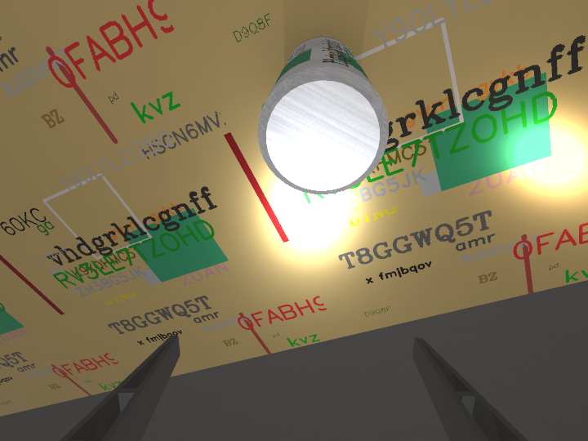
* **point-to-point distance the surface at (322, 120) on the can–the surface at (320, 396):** 172 centimeters
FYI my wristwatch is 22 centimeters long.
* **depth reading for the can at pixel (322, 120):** 13 centimeters
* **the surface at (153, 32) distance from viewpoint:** 24 centimeters
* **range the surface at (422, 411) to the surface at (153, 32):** 186 centimeters
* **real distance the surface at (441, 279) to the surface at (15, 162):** 41 centimeters
